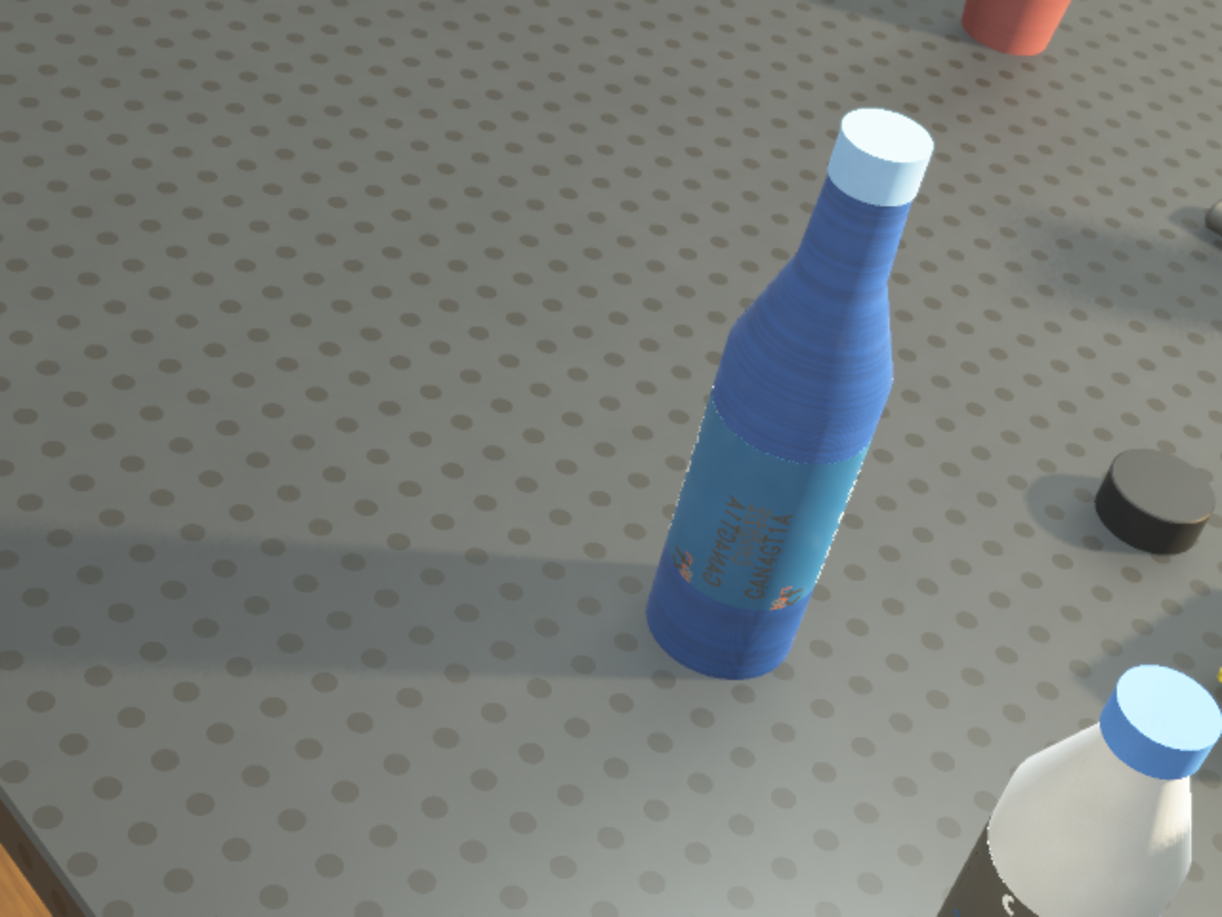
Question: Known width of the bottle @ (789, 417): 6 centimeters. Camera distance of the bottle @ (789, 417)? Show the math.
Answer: Real size ≈ 6.0 cm (from the question)
Endpoints: (719, 367), (877, 419)
Size in the image = sqrt((877 - 719)^2 + (419 - 367)^2) = 166 px
Focal length ≈ 1890 px
Depth = focal length * real size / size in the image = 1890 * 6.0 / 166 = 68.3 cm
